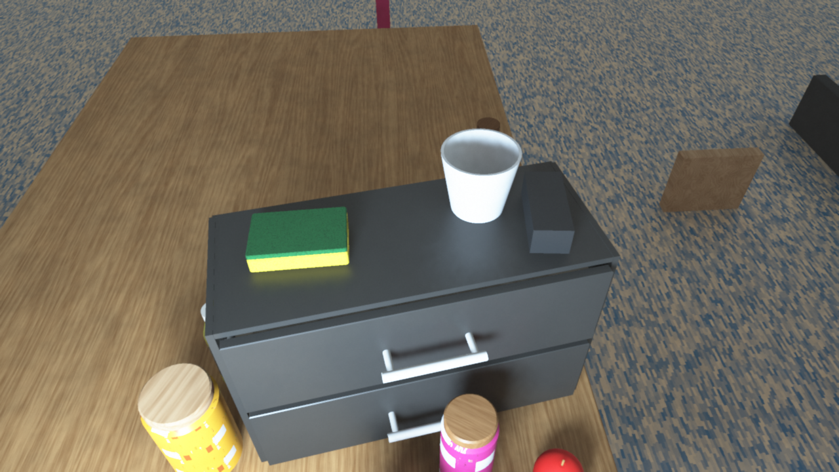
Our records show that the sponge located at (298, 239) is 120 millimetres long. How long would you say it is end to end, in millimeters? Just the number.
120
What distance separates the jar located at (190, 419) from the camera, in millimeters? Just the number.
700
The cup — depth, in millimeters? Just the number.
764
